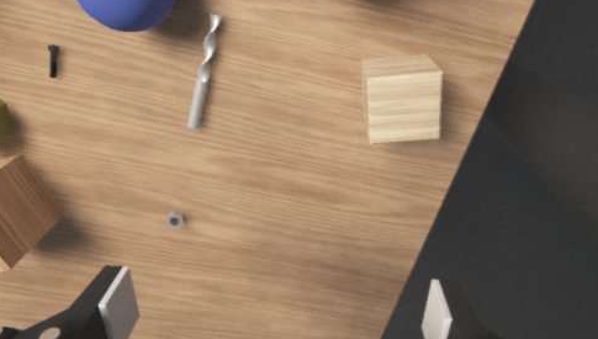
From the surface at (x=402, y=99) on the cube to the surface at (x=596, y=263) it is 1277 millimetres.
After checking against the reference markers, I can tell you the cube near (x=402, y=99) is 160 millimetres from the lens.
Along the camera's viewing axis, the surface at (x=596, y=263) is 1075 millimetres out.
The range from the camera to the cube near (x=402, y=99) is 160 millimetres.
